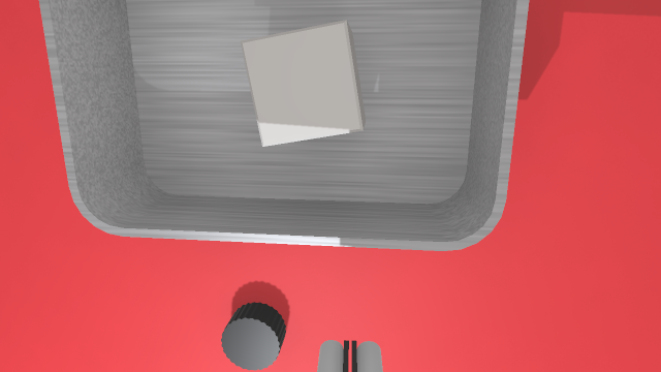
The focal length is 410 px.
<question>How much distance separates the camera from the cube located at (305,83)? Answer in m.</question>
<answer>0.131m</answer>
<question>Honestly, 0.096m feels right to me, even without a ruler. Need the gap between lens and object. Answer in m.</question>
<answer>0.131m</answer>
